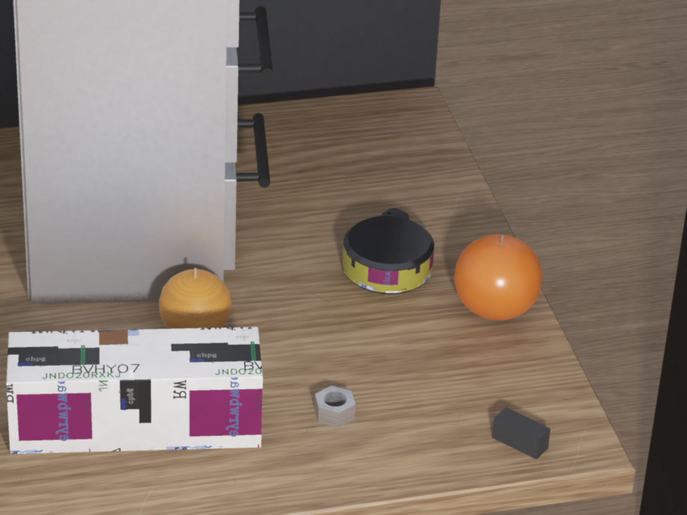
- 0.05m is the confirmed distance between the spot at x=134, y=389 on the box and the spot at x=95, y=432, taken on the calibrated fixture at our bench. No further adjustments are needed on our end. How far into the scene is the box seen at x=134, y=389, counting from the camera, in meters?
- ~1.75m
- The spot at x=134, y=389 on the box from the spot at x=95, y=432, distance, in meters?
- 0.05m
